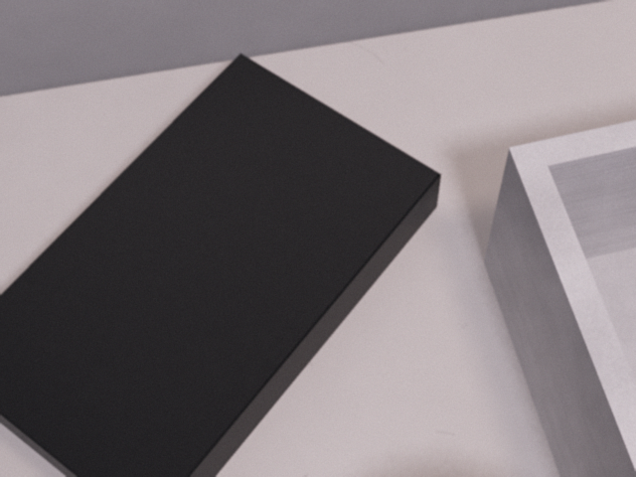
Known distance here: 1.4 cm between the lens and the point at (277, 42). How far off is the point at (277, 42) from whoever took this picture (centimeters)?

It looks closer to 57.7 cm, so I'd double-check that 1.4 cm.

